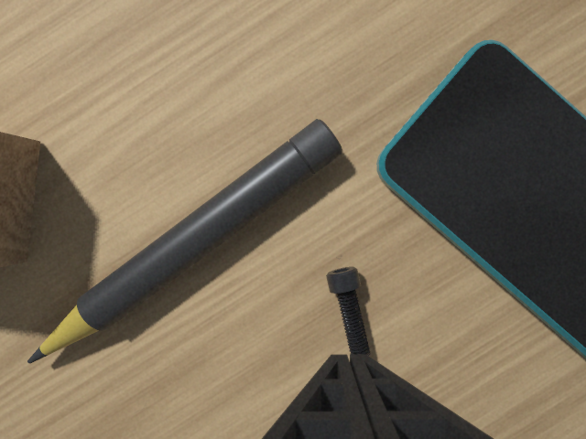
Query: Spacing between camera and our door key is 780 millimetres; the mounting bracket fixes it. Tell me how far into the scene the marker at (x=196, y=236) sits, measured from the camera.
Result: Roughly 148 millimetres.
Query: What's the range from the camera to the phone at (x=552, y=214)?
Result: Roughly 151 millimetres.
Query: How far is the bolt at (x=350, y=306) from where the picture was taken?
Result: Roughly 154 millimetres.
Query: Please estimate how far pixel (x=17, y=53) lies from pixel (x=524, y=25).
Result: Roughly 199 millimetres.
